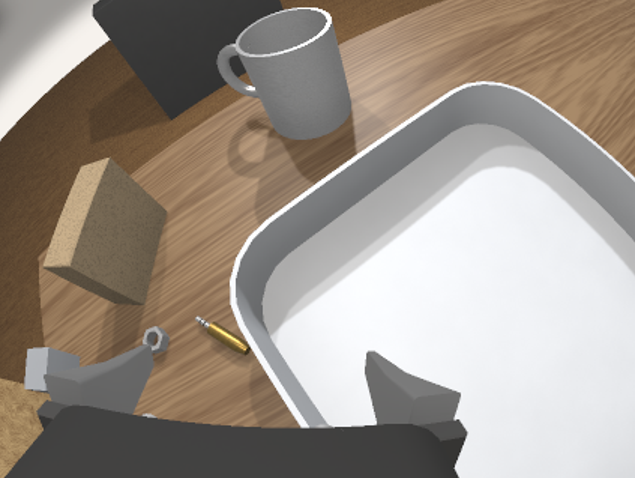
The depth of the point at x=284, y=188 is 0.242 m.
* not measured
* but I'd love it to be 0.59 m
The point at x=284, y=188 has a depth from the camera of 0.242 m.
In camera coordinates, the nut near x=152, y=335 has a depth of 0.207 m.
